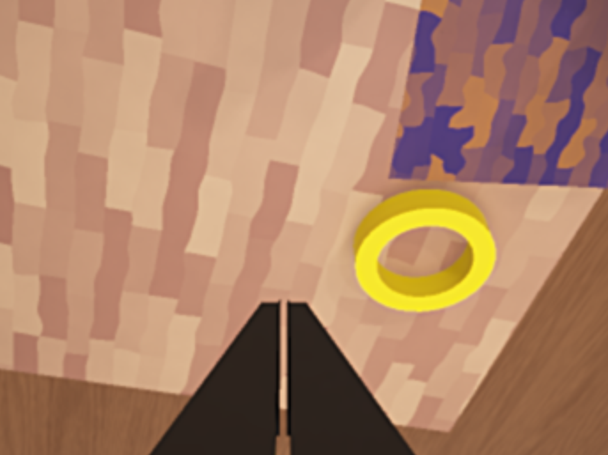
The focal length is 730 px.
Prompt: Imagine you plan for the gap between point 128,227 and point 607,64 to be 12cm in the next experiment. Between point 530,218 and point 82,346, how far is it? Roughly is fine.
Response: about 41cm

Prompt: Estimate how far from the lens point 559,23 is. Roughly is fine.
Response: about 47cm

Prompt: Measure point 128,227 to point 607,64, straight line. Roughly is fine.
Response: about 37cm

